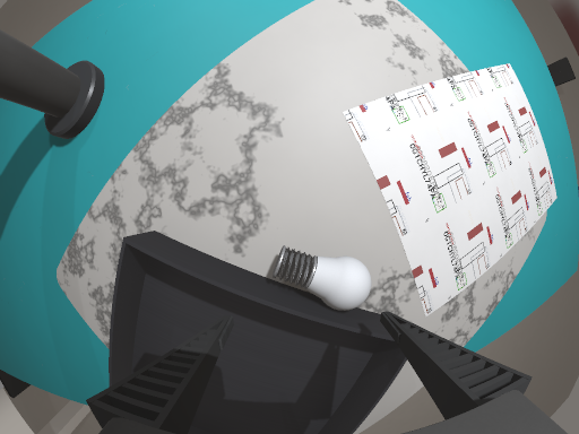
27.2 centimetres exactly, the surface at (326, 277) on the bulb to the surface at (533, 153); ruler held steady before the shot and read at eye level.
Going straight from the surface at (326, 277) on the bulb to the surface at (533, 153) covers 27.2 centimetres.
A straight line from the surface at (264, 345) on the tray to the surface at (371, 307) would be 8.4 centimetres long.
